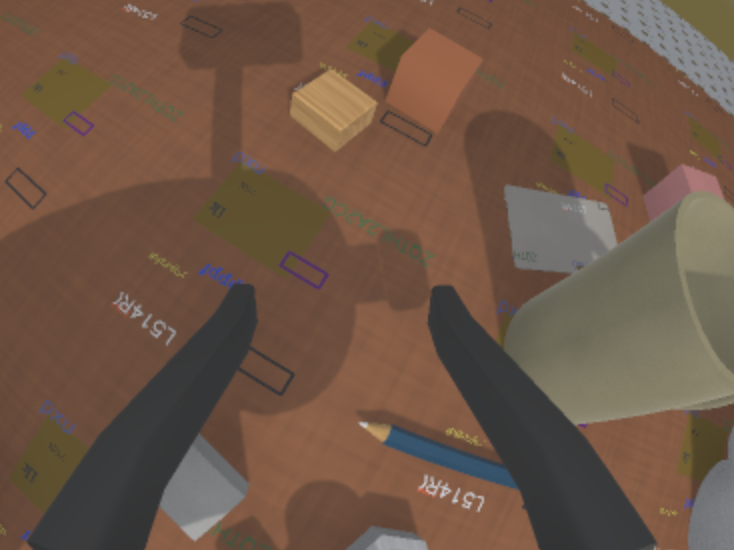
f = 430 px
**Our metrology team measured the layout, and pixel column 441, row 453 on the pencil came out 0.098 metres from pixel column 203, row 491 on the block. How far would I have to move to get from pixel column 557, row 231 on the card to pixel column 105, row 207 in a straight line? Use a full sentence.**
Going straight from pixel column 557, row 231 on the card to pixel column 105, row 207 covers 0.254 metres.

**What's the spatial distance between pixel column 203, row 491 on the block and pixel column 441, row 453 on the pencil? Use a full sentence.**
The direct distance between pixel column 203, row 491 on the block and pixel column 441, row 453 on the pencil works out to 0.098 metres.

